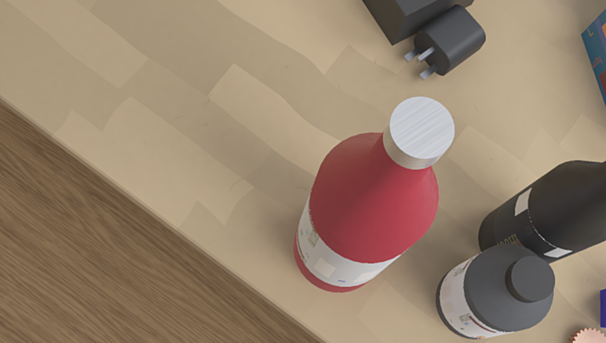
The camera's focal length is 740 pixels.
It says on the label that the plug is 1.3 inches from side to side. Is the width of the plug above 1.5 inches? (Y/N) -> N.
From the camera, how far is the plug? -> The camera is 18.8 inches from the plug.
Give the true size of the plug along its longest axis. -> 1.9 inches end to end.
